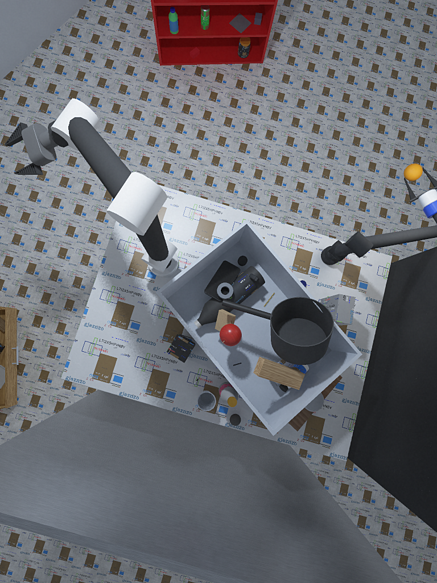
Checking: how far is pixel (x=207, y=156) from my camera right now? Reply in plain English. Seen from the camera, pixel (x=207, y=156) lies at a depth of 2.292 meters.
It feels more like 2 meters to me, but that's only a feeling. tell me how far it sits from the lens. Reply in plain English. Relative to the camera, pixel (x=207, y=156) sits at a depth of 2.292 meters.
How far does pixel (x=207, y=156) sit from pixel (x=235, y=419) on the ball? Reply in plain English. A string stretched from pixel (x=235, y=419) on the ball to pixel (x=207, y=156) would measure 1.771 meters.
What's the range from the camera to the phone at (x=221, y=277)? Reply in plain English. The scene depth at the phone at (x=221, y=277) is 1.258 meters.
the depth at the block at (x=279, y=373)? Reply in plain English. The block at (x=279, y=373) sits 1.089 meters from the camera.
